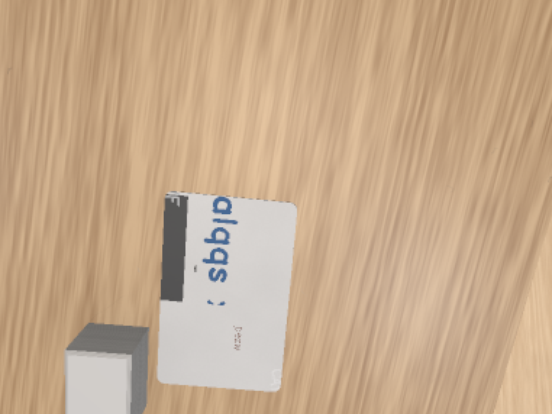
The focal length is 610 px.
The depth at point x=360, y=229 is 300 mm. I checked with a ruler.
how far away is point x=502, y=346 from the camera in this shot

309 mm

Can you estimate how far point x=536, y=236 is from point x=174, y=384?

201 mm

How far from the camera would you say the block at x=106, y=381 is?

285 mm

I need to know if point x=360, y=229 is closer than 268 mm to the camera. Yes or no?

no

